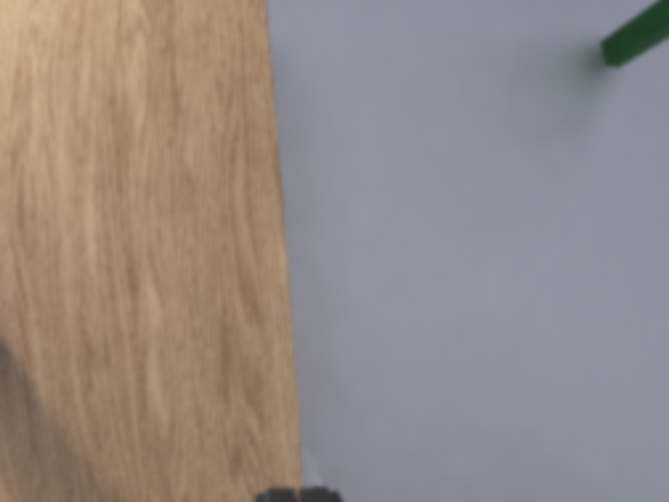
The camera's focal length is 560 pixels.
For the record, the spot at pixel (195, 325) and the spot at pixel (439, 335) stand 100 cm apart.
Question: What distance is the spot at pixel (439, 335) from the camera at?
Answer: 132.1 cm.

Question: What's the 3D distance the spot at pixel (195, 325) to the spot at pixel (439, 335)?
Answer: 100 cm.

